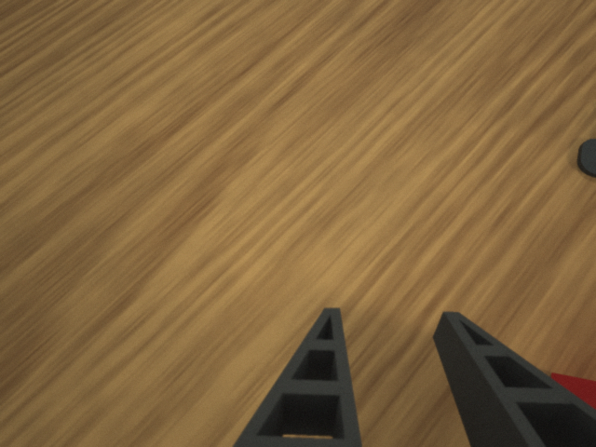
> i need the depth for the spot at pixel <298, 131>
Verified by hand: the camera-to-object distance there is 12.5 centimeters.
12.5 centimeters.
